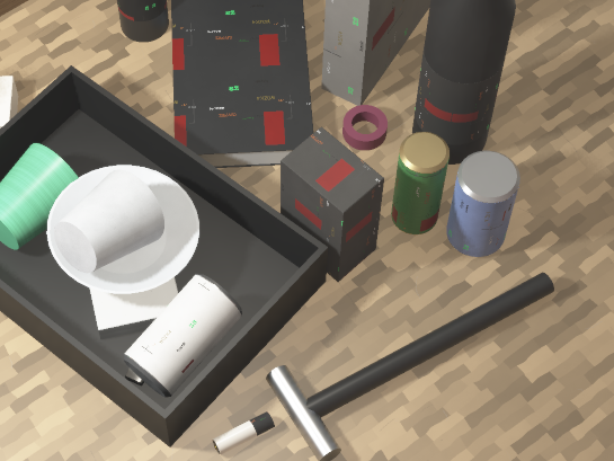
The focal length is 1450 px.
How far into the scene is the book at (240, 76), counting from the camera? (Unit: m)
around 1.7 meters
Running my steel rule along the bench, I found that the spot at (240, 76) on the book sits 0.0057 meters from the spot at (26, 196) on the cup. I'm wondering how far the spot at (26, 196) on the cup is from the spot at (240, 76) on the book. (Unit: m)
That 0.0057 meters doesn't fit this picture. I'd estimate 0.3 meters.
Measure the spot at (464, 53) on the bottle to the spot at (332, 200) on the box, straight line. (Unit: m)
around 0.2 meters
